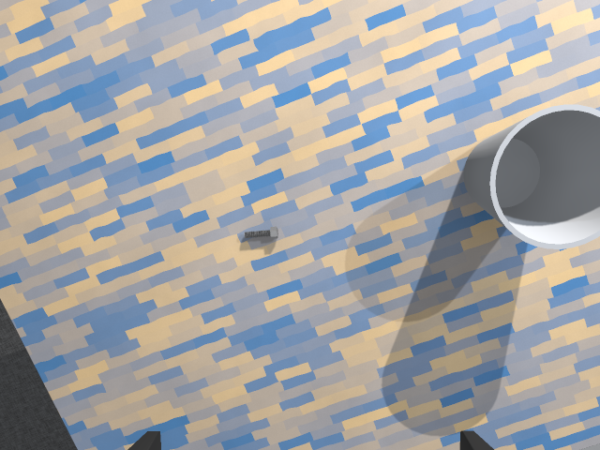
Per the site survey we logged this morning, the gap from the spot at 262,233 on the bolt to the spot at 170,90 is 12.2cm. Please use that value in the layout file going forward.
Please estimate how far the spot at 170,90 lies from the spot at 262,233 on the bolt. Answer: 12.2cm
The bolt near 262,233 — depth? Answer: ~31.7cm
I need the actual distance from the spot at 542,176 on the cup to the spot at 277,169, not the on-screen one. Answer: ~18.8cm
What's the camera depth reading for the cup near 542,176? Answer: ~30.4cm
